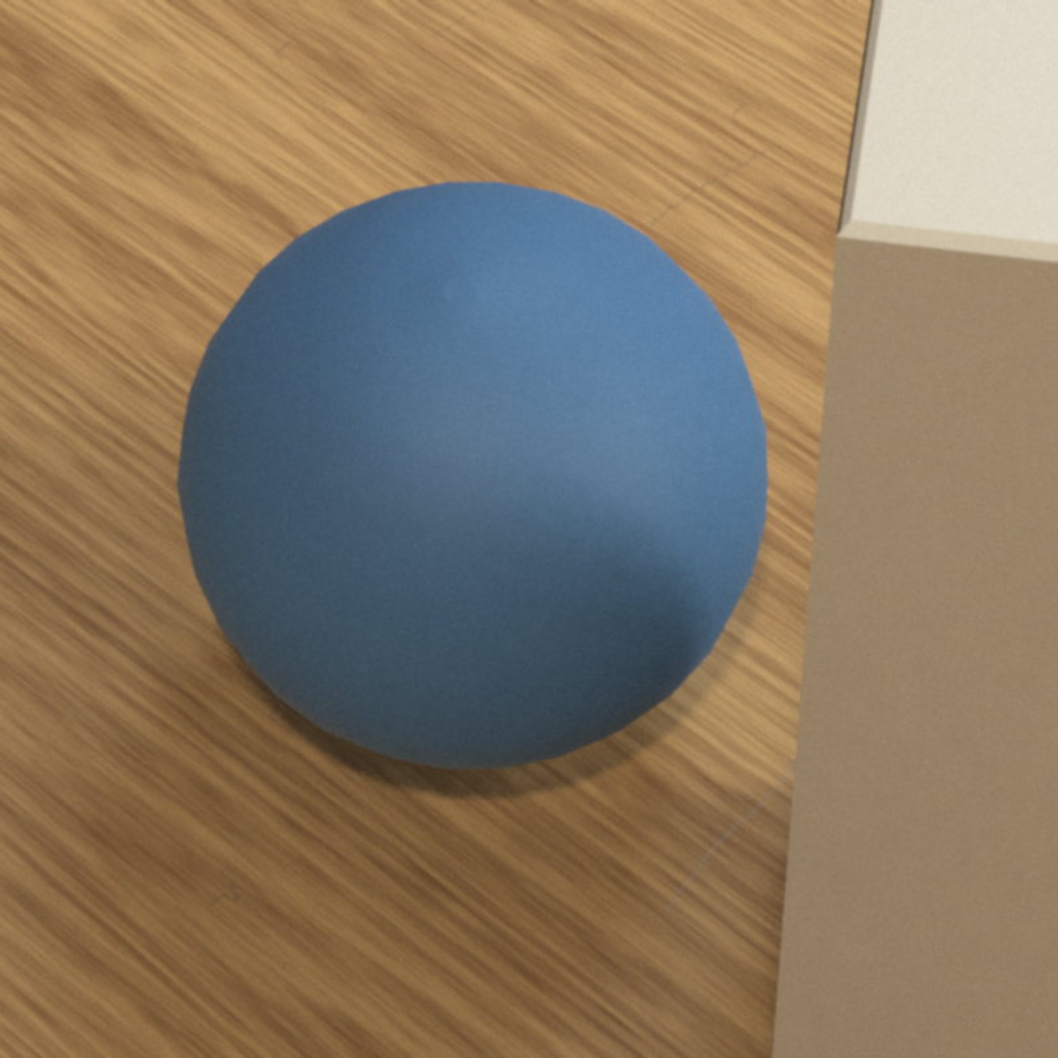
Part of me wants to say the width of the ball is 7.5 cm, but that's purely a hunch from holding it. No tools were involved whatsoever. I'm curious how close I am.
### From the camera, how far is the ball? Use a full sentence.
Along the camera's viewing axis, the ball is 31.4 cm out.

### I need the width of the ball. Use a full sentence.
The ball has a width of 6.5 cm.

